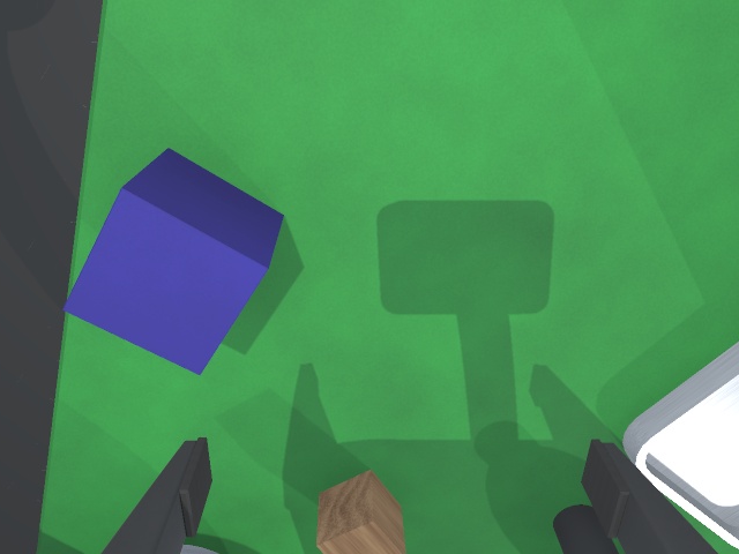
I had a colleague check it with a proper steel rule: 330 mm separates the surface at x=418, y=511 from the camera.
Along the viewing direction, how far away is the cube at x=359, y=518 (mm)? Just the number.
289
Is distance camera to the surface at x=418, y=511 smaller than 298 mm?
no
